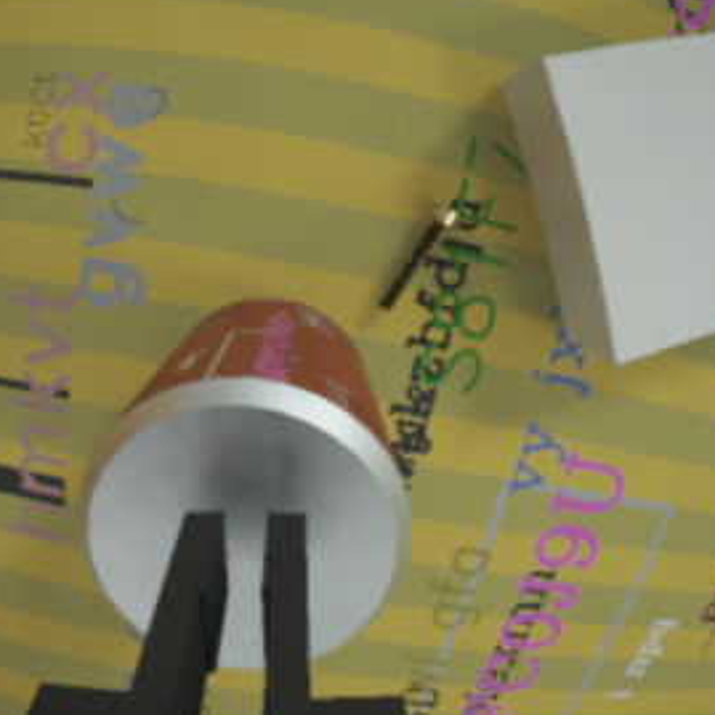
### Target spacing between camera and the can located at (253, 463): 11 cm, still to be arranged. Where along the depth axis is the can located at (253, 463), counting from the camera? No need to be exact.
Around 12 cm

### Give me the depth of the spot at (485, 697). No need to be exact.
Around 28 cm

